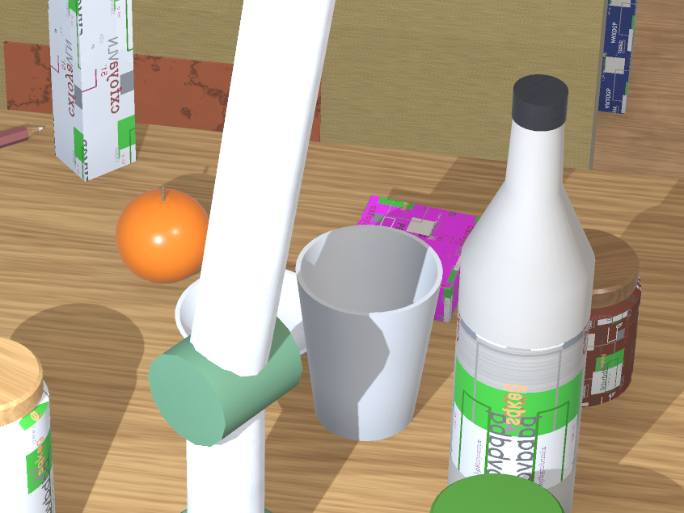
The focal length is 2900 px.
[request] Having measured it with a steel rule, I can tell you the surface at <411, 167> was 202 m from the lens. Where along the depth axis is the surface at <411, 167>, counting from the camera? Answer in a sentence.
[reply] 202 m can't be right. It looks like about 202 cm.
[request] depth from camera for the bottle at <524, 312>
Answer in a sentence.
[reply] That's 162 cm.
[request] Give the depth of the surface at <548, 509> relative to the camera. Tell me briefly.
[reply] Estimated at 159 cm.
